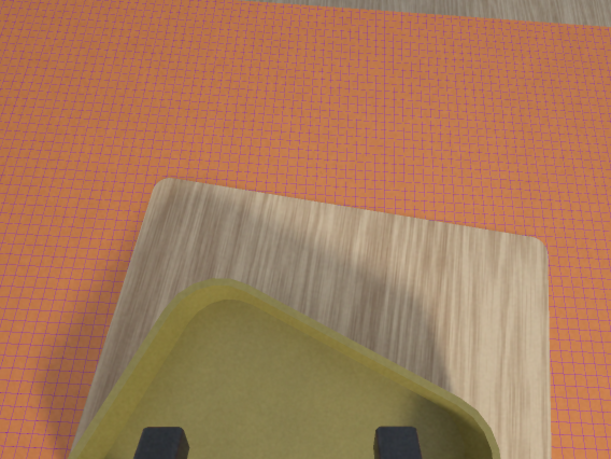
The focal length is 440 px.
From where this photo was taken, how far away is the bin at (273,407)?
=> roughly 393 mm
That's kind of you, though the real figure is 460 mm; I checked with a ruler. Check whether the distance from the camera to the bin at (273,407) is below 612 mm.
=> yes
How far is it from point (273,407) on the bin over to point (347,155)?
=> roughly 317 mm
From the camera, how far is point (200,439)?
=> roughly 449 mm
